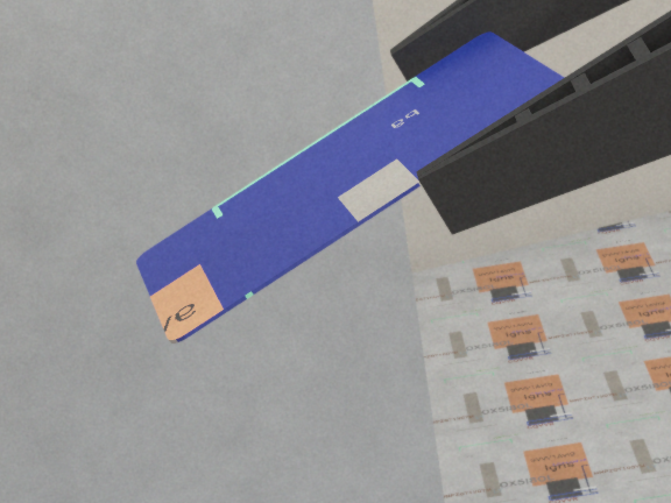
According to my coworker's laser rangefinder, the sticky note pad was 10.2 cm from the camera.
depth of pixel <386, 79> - 295 cm
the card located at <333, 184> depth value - 38.4 cm
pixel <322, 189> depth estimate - 38.5 cm
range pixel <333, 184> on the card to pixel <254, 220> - 1.8 cm
